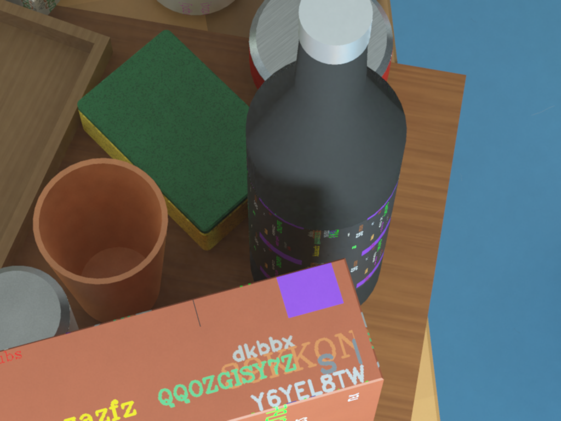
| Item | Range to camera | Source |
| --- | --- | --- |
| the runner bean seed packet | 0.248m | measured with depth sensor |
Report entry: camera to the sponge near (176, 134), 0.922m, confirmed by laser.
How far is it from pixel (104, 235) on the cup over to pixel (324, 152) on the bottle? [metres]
0.231 m

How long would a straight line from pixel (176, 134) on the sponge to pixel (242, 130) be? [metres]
I get 0.038 m.

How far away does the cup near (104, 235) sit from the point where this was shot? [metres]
The depth is 0.915 m.

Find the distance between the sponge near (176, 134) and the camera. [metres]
The camera is 0.922 m from the sponge near (176, 134).

